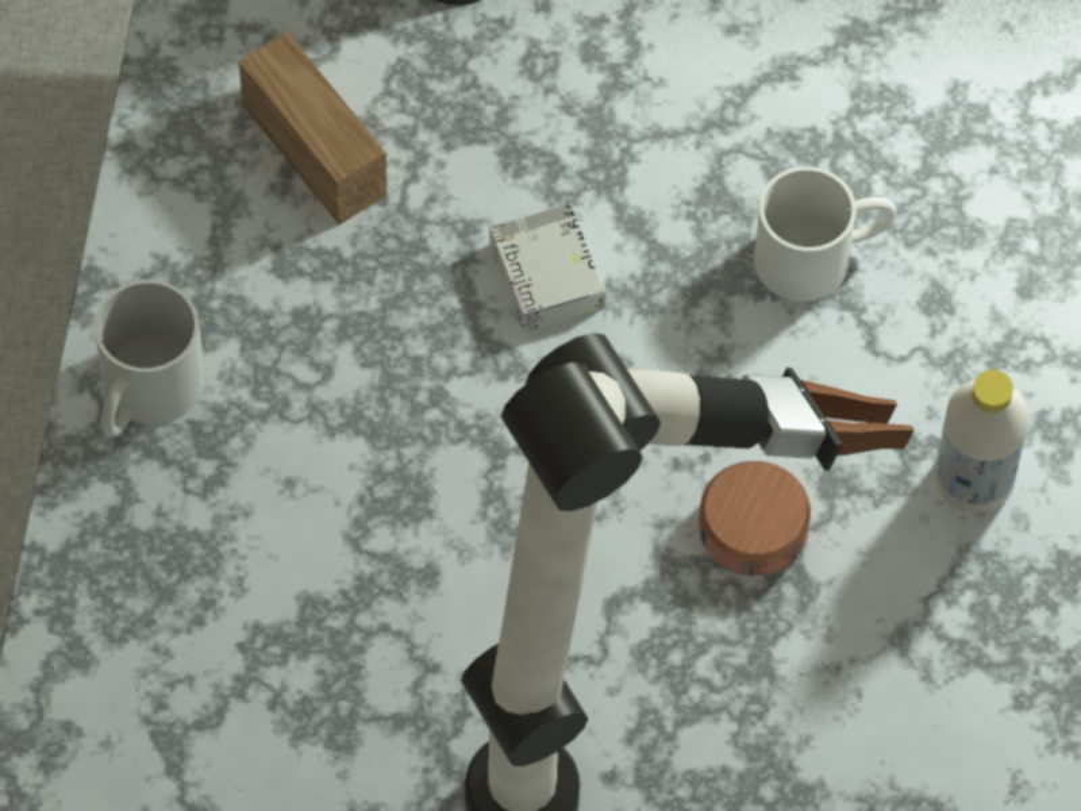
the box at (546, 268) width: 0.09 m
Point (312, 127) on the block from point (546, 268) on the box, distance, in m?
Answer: 0.27 m
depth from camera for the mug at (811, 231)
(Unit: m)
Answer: That's 4.86 m.
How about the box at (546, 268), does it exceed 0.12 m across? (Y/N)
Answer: N
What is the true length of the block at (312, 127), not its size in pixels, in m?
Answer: It's 0.19 m long.
